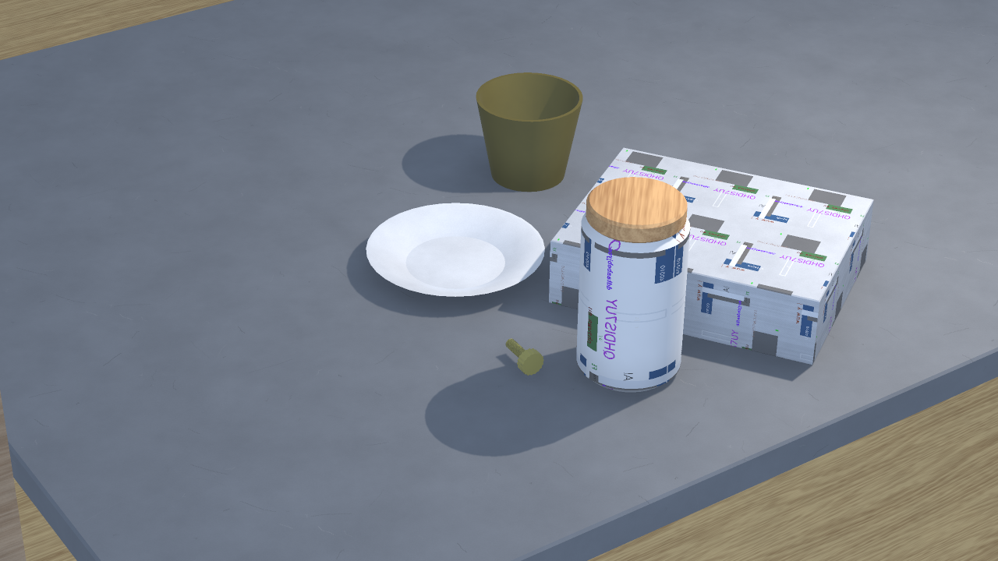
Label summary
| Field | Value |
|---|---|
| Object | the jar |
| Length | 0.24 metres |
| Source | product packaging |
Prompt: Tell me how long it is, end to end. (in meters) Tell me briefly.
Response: The overall length of the jar works out to 0.24 metres.

